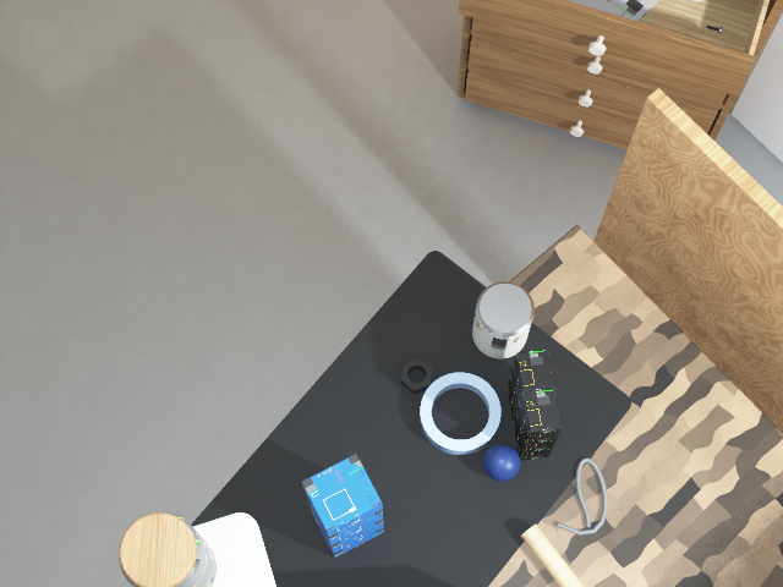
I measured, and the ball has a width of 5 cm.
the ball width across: 5 cm
